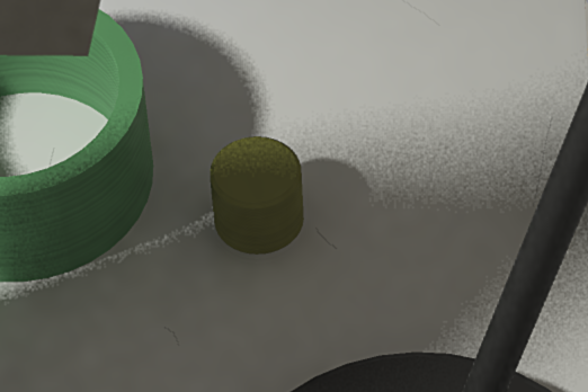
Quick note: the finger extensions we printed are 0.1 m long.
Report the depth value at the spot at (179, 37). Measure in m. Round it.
0.96 m

